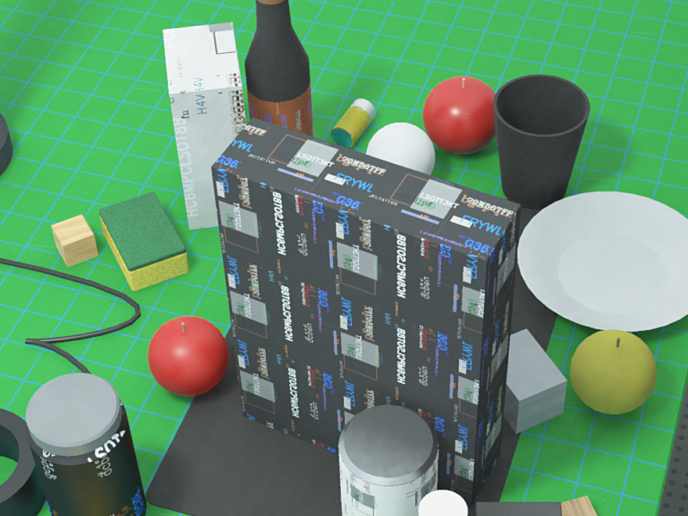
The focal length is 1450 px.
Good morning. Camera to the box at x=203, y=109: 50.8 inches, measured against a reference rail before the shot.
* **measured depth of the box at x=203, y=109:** 50.8 inches
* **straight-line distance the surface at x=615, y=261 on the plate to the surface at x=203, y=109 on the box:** 15.9 inches
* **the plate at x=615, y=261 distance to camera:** 52.9 inches
